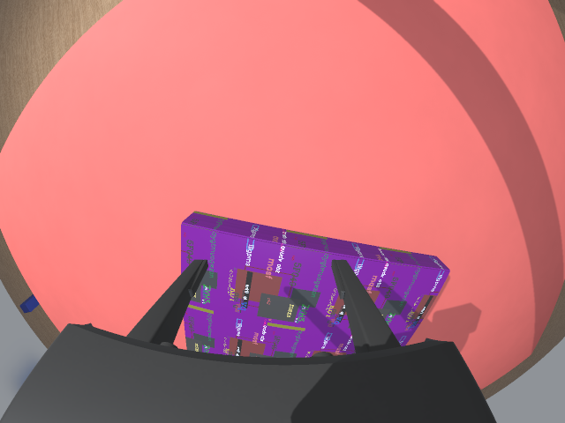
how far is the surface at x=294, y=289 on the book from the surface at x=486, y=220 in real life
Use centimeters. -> approximately 21.1 cm
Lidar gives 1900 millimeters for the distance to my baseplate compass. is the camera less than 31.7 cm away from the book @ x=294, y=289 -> yes
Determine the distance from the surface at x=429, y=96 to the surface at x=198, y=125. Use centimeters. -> approximately 18.9 cm
